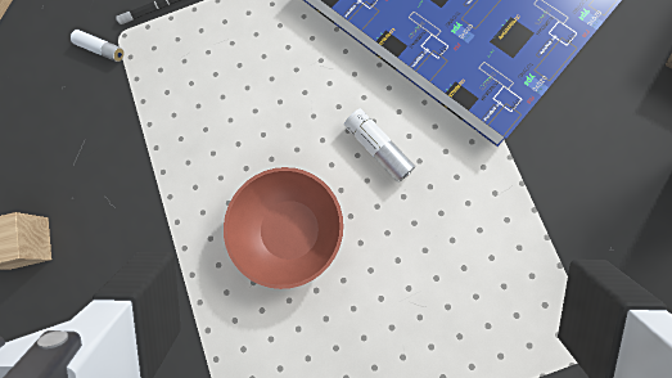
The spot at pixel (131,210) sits 40.7cm from the camera.
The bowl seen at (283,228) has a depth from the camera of 38.8cm.
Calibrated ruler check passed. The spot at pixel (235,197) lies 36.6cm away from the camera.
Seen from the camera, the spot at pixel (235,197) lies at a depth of 36.6cm.
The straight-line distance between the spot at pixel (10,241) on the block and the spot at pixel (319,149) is 26.6cm.
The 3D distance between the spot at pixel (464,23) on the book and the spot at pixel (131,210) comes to 33.9cm.
